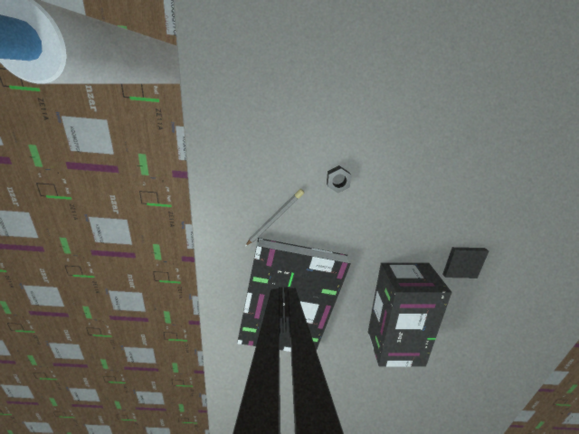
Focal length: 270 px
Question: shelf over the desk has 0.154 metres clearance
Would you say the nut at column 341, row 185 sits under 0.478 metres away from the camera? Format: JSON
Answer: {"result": true}

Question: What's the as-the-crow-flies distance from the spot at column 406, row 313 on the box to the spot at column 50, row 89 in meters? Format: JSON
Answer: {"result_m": 1.245}

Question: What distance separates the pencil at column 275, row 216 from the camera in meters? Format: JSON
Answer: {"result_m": 0.422}

